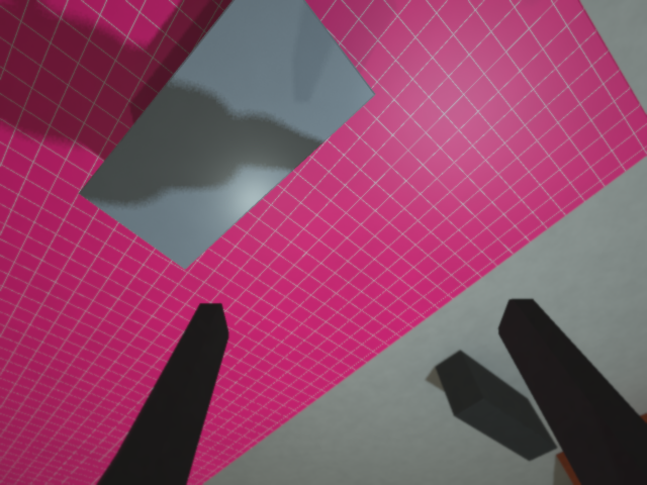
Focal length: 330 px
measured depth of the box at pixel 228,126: 6.8 inches.
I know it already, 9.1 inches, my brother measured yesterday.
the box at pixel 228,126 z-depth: 9.1 inches.
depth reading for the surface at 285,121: 9.1 inches.
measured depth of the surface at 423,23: 11.6 inches.
